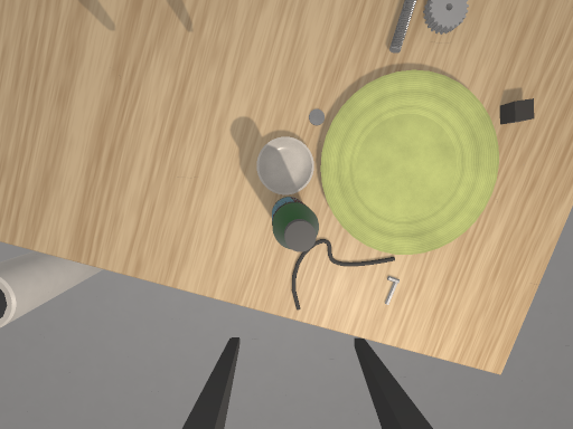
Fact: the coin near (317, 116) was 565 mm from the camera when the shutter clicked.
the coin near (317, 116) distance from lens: 565 mm.
